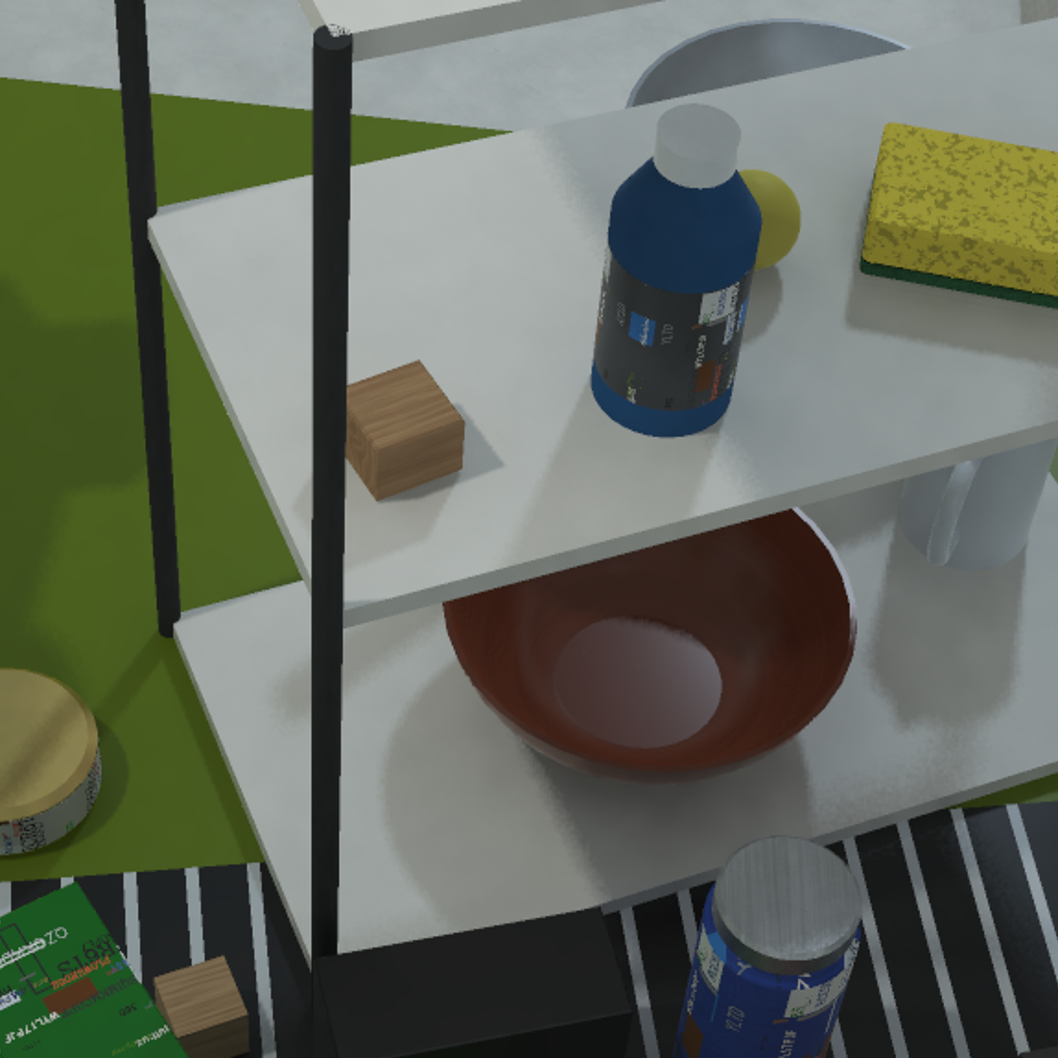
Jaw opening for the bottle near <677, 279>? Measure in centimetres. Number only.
5.3
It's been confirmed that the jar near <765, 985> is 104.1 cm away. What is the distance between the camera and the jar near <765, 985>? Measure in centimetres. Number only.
104.1
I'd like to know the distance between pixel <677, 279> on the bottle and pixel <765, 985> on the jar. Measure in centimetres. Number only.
27.9
